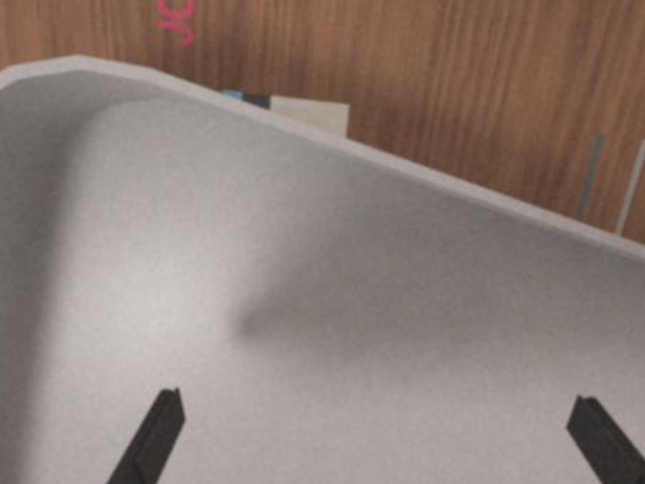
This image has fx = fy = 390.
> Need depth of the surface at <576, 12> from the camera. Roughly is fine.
Its depth is about 11 centimeters.
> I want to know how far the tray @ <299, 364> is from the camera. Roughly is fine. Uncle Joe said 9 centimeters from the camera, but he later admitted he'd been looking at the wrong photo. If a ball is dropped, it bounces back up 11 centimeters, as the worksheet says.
The camera is 13 centimeters from the tray @ <299, 364>.
